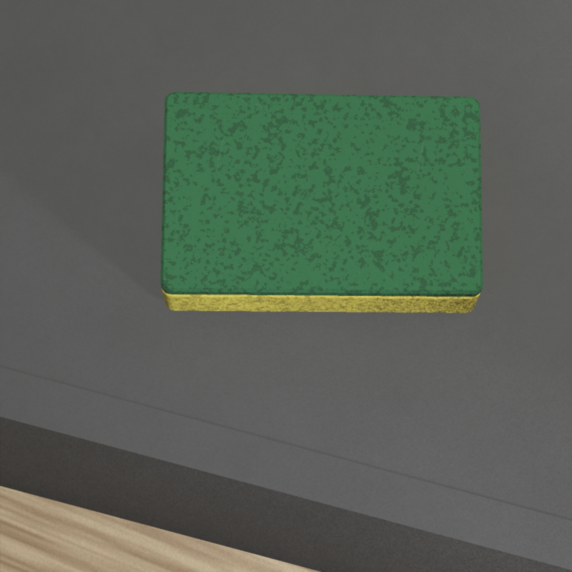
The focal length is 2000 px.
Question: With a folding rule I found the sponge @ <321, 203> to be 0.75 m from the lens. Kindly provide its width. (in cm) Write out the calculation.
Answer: Depth = 75.0 cm, as given
Edge pixels: (321, 311), (324, 95)
Apparent span = √((324 − 321)² + (311 − 95)²) = 216 px
Physical span = depth × apparent span ÷ focal length = 75.0 × 216 ÷ 2000 = 8.1 cm
